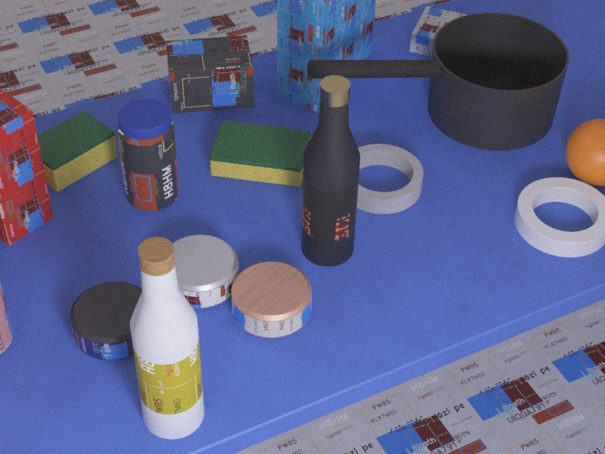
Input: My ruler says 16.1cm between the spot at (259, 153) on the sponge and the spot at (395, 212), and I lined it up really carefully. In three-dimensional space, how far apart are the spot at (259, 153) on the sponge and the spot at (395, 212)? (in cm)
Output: 16.1cm.
